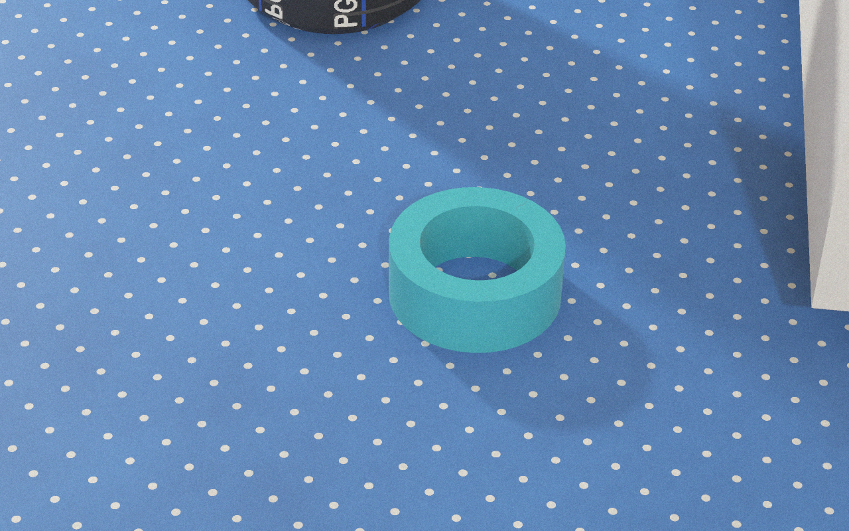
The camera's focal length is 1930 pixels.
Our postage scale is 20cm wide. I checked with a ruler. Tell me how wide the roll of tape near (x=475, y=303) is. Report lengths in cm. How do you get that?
Depth ≈ 53.2 cm
Edges: (389, 270), (563, 270)
Size in the image = 563 − 389 = 174 px
Physical size = depth × size in the image ÷ focal length = 53.2 × 174 ÷ 1930 = 4.8 cm
